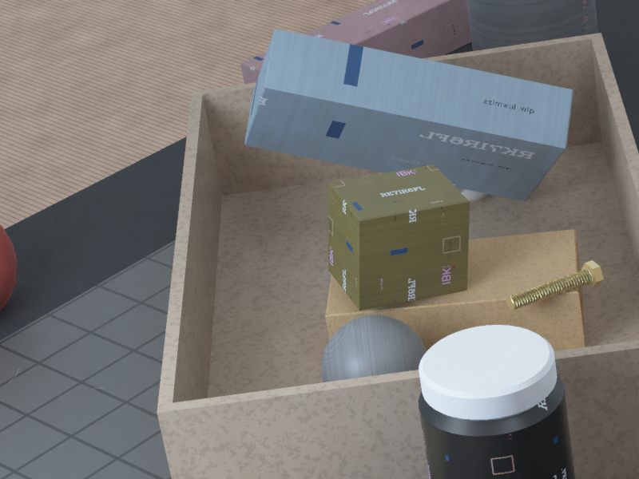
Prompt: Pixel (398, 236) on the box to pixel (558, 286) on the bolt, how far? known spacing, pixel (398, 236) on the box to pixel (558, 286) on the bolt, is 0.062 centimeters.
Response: About 8.9 centimeters, going by the photo. Is 0.062 centimeters a typo?

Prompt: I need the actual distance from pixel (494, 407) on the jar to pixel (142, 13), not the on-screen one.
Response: Around 249.6 centimeters.

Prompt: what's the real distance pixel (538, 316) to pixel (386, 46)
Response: Around 40.6 centimeters.

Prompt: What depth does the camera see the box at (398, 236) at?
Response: I'd estimate 116.7 centimeters.

